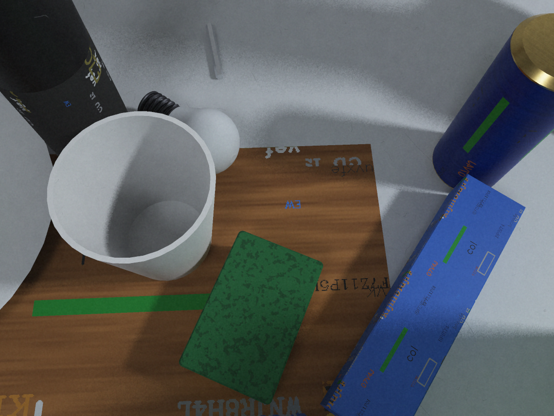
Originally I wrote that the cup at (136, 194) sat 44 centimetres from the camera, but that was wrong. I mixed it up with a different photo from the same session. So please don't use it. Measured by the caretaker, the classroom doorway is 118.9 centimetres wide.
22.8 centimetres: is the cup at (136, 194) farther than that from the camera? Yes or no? Yes
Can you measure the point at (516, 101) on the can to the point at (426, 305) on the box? Approx. 12.9 centimetres
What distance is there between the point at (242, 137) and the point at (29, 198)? Approx. 16.5 centimetres
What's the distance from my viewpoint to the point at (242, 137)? Approx. 37 centimetres
